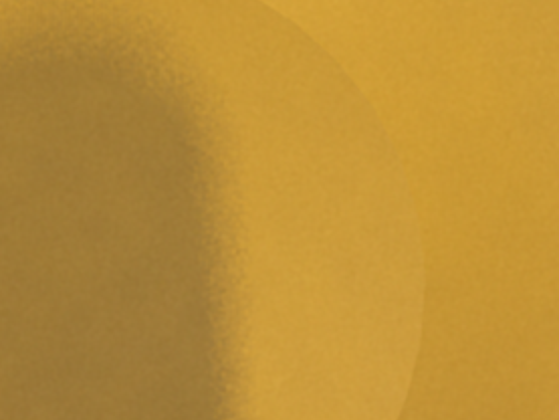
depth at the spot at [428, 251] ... 21.6 centimetres
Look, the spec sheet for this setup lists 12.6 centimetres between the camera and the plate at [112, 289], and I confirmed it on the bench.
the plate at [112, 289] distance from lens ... 12.6 centimetres
